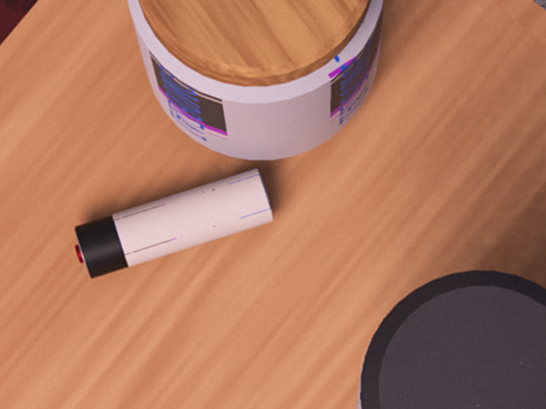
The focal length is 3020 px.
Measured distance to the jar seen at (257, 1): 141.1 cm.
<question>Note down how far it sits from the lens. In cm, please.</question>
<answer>141.1</answer>
